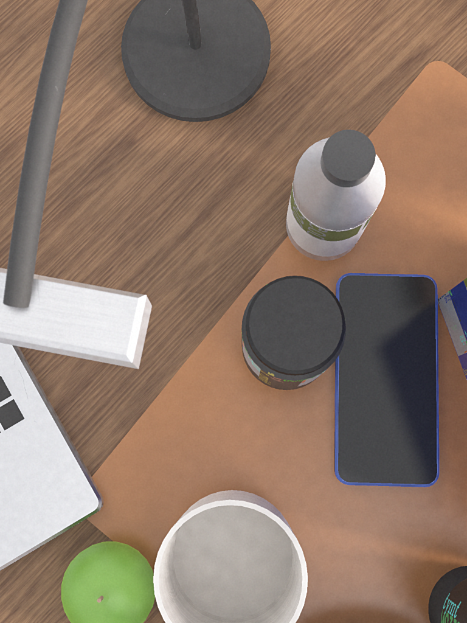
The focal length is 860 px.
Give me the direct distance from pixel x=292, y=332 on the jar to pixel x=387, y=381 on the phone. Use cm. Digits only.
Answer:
13.5
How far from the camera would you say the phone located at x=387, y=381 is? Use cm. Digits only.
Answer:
61.2
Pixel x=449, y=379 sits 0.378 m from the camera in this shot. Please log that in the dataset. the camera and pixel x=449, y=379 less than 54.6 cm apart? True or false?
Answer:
True
